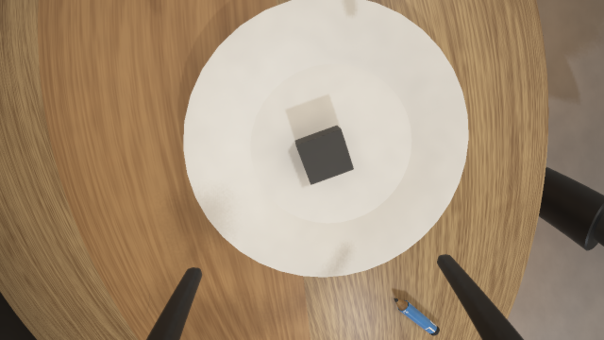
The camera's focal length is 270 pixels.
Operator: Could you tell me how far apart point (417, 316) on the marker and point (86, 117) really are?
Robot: 36.2 cm.
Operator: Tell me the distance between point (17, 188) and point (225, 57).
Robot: 28.2 cm.
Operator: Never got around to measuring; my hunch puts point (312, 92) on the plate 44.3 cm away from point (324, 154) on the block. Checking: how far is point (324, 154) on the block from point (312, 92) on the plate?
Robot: 4.1 cm.
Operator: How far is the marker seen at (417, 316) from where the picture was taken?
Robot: 24.1 cm.
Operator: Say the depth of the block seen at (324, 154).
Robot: 17.1 cm.
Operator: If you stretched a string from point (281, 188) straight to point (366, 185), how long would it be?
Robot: 6.2 cm.
